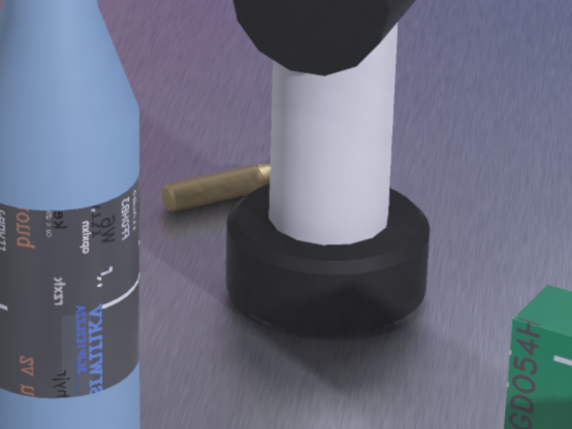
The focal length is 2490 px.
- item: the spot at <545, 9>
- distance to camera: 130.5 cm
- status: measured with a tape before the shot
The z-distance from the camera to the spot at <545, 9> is 130.5 cm.
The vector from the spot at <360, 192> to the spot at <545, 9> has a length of 34.7 cm.
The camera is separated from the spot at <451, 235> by 108.1 cm.
